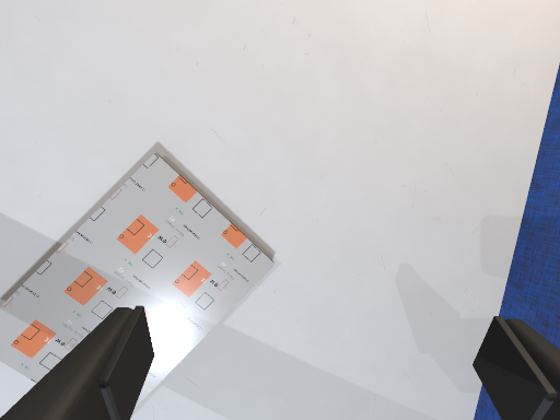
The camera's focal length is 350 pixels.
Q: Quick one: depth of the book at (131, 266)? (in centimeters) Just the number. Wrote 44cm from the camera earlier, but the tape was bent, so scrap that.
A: 34.7
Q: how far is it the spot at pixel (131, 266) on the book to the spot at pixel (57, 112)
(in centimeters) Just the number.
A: 15.9
